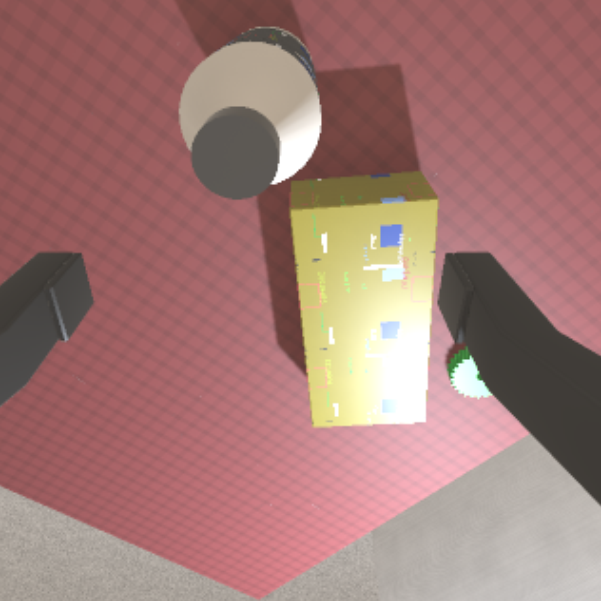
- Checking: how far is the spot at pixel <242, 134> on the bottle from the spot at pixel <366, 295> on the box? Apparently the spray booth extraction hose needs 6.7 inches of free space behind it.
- about 7.9 inches
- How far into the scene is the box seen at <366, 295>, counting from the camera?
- about 12.8 inches
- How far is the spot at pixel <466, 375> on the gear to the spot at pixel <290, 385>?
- about 6.4 inches
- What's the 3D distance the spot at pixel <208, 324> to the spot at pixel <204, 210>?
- about 4.4 inches
